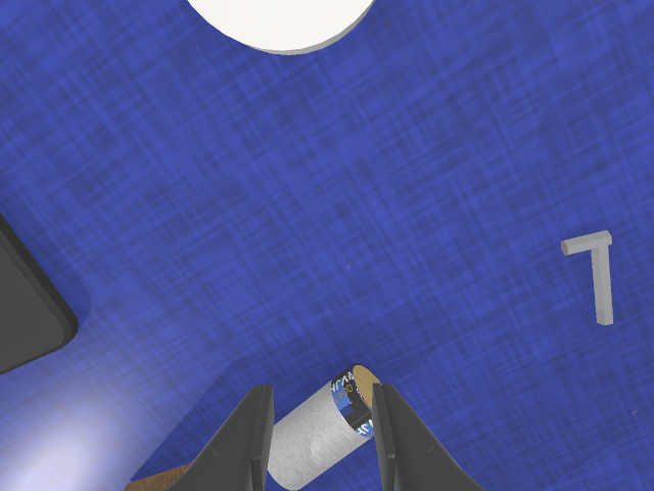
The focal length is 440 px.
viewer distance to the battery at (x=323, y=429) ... 0.163 m
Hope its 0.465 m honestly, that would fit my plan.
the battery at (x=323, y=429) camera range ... 0.163 m
